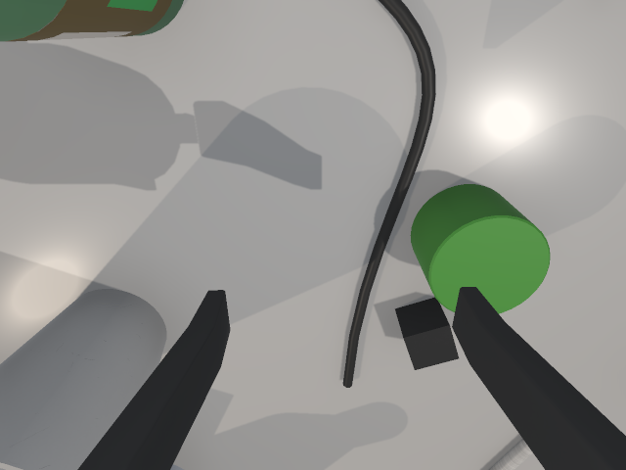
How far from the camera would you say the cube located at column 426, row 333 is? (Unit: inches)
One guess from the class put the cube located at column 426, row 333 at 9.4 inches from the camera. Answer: about 8.4 inches
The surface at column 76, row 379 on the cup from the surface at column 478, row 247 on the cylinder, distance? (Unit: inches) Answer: about 7 inches
